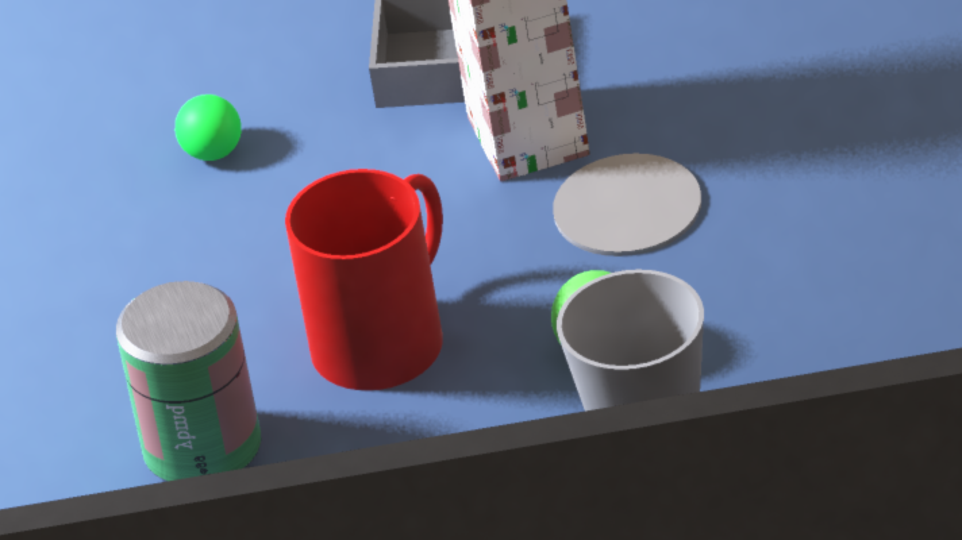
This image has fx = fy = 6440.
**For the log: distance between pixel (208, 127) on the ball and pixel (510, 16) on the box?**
0.23 m

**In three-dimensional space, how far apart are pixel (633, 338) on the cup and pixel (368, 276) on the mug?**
0.17 m

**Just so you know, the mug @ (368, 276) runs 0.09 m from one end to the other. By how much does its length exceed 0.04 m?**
0.05 m

